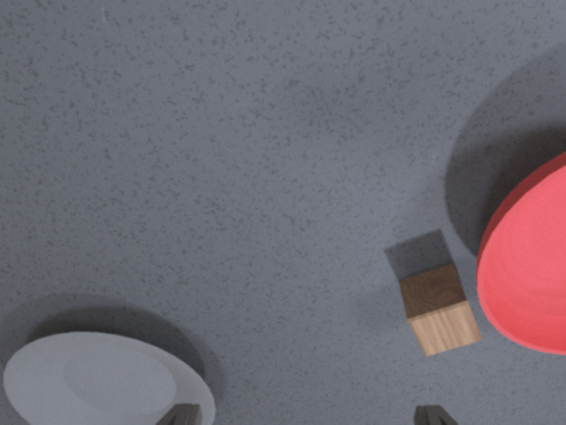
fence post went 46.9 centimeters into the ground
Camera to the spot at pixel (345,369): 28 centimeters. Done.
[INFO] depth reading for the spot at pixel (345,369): 28 centimeters.
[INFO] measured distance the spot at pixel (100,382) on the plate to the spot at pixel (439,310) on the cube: 21.5 centimeters.
